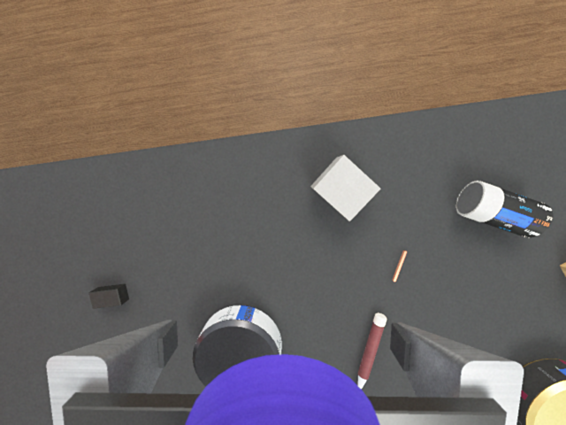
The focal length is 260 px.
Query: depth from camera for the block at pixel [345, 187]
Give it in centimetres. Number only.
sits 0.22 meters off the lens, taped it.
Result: 22
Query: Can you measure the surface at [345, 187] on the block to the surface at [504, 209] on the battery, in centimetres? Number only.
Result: 13.6
